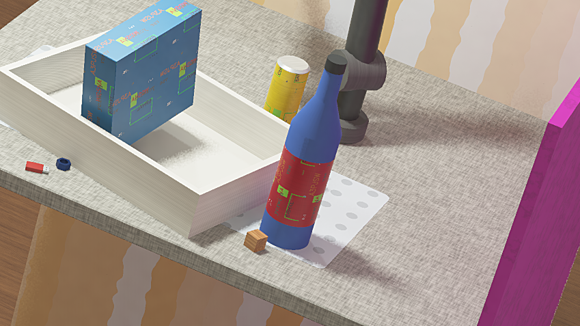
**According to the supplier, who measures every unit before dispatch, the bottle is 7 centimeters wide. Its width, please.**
7 centimeters.

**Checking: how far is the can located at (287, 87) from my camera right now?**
372 centimeters.

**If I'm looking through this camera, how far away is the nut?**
353 centimeters.

